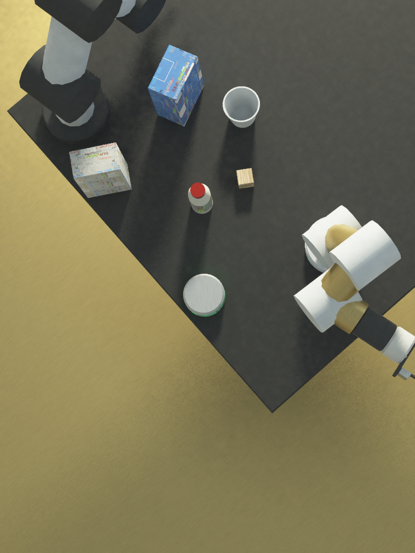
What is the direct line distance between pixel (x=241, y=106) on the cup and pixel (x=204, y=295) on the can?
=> About 0.42 m.
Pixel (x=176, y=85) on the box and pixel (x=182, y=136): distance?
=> About 0.18 m.
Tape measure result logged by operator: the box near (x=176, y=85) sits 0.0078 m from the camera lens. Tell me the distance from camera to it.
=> 0.0078 m can't be right. It looks like about 2.25 m.
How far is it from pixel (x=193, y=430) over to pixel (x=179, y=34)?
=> About 1.19 m.
